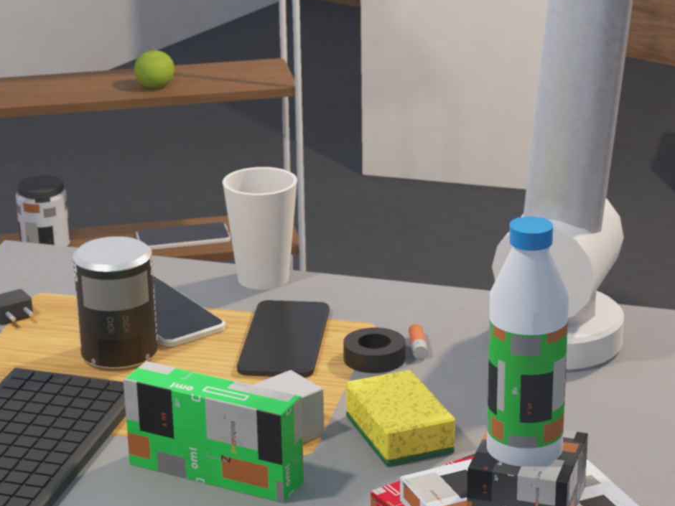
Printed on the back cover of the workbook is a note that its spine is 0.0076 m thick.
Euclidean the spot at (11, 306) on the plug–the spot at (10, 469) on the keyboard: 0.32 m.
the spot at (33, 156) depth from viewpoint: 4.51 m.
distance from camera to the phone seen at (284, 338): 1.79 m.
